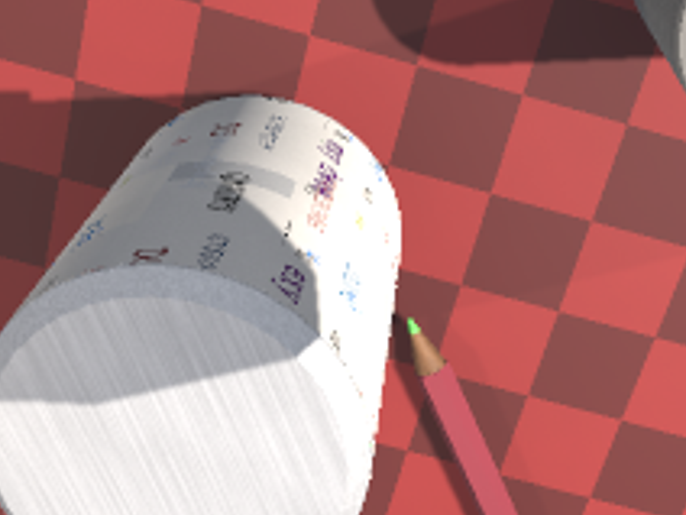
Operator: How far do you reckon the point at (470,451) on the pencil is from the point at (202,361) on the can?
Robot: The distance is about 13.9 cm.
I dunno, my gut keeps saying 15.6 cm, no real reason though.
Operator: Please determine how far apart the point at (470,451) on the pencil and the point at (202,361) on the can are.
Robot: My estimate is 13.9 cm.
